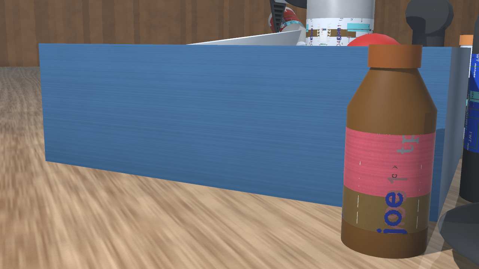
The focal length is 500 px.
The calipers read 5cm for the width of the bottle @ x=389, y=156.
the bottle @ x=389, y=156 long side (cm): 12
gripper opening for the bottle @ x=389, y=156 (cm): 5
